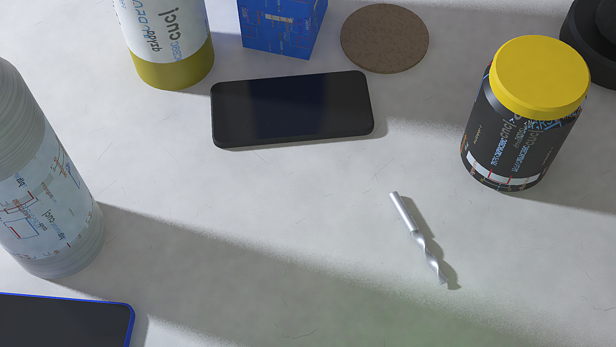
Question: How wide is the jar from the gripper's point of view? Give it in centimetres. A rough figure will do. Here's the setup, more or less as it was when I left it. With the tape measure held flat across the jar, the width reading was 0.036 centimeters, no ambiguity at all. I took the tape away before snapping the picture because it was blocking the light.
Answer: That 0.036 centimeters doesn't fit this picture. I'd estimate 7 centimeters.

